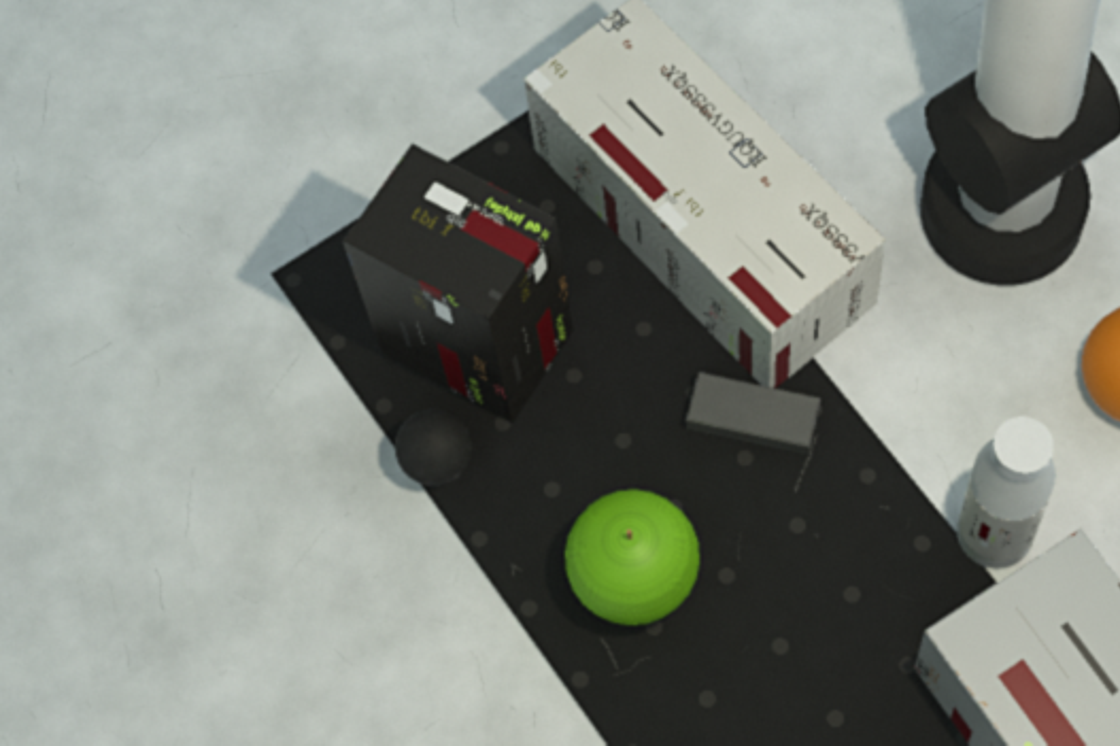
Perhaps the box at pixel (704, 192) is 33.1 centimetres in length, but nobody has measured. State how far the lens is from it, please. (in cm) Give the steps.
True size: about 22.8 cm
Endpoints: (562, 50), (843, 331)
Size in the image = sqrt((843 - 562)^2 + (331 - 50)^2) = 397 px
Focal length: about 2330 px
Distance = focal length * true size / size in the image = 2330 * 22.8 / 397 = 133.8 cm
